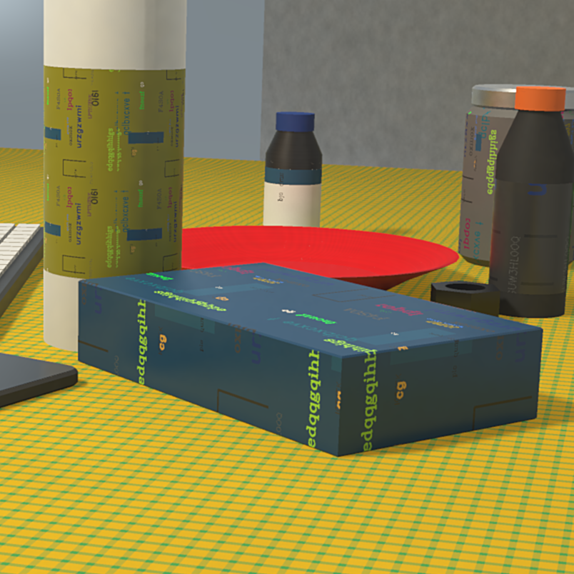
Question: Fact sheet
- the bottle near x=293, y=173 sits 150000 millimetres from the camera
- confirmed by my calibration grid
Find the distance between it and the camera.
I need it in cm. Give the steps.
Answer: 150000 millimetres can't be right, so I'll go by the picture.
Real size ~ 4.4 cm
Endpoints: (264, 168), (321, 170)
Size in pixels = sqrt((321 - 264)**2 + (170 - 168)**2) = 57 px
Focal length ~ 1580 px
Depth = focal length * real size / size in pixels = 1580 * 4.4 / 57 = 122.0 cm
